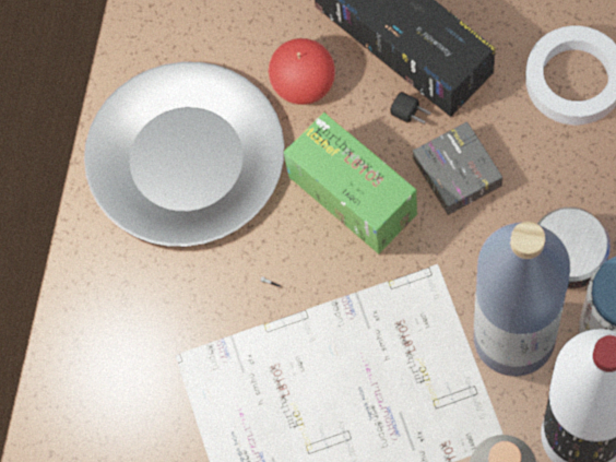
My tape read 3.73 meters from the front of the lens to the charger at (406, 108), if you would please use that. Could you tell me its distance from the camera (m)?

3.73 meters

